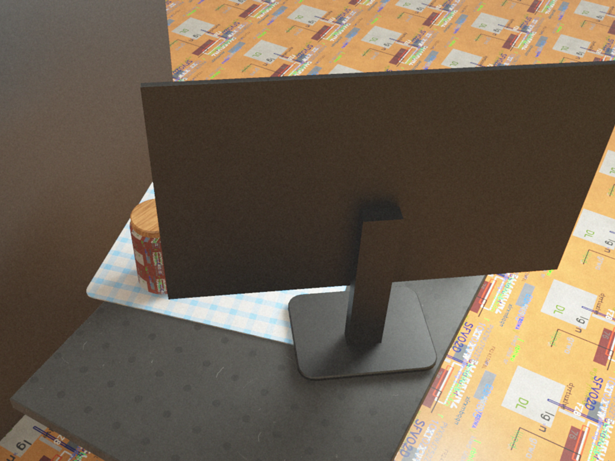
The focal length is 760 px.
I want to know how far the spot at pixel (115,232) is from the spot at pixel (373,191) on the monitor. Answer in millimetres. 1025 millimeters
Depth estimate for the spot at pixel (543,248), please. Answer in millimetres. 1140 millimeters
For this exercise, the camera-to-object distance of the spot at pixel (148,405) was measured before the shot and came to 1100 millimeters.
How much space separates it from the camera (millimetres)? 1100 millimeters
